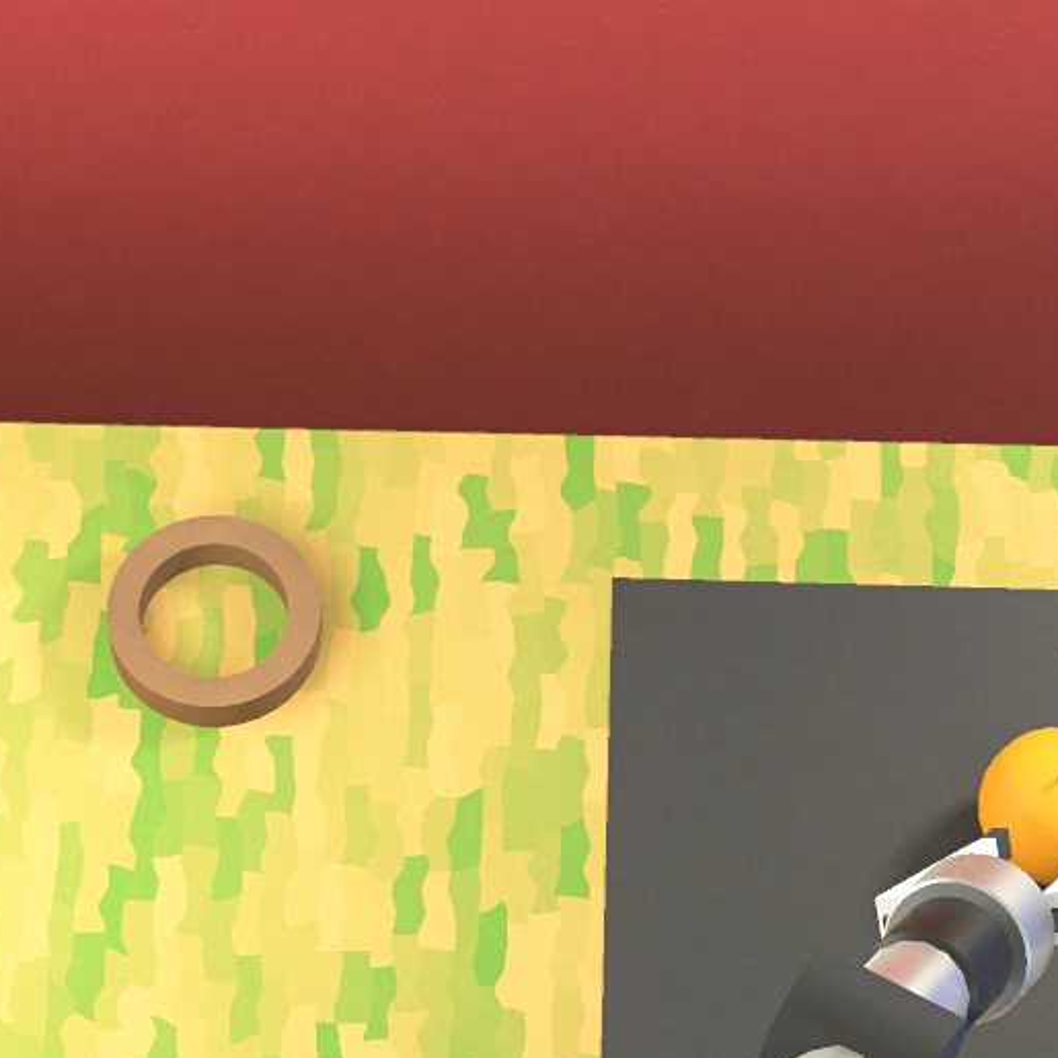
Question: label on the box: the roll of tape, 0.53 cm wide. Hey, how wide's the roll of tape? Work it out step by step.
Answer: 0.53 cm can't be right, so I'll go by the picture.
Depth ≈ 269.1 cm
Endpoints: (107, 621), (321, 621)
Size in the image = 321 − 107 = 214 px
Focal length ≈ 5320 px
Actual size = depth × size in the image / focal length = 269.1 × 214 / 5320 = 10.8 cm
